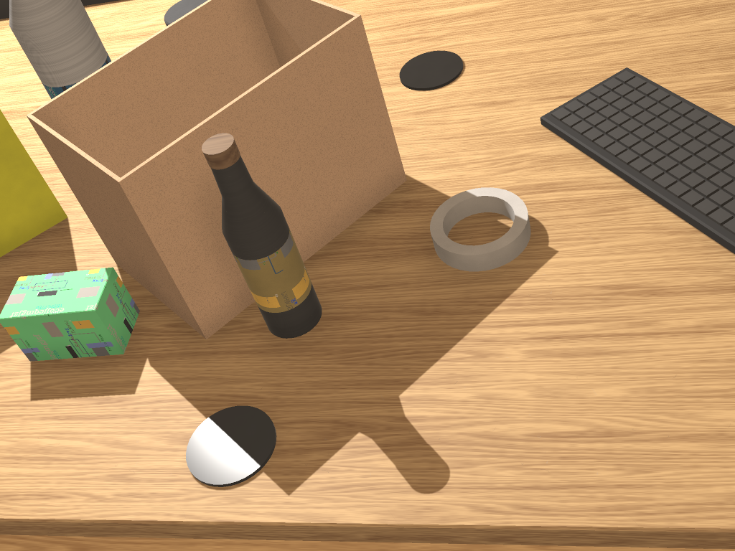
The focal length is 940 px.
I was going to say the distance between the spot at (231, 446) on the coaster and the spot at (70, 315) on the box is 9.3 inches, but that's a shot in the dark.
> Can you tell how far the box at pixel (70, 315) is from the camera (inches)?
38 inches
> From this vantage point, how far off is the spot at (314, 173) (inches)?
39.1 inches
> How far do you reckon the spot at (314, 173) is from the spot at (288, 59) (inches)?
7.9 inches
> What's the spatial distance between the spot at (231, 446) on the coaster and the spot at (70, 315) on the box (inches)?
9.2 inches
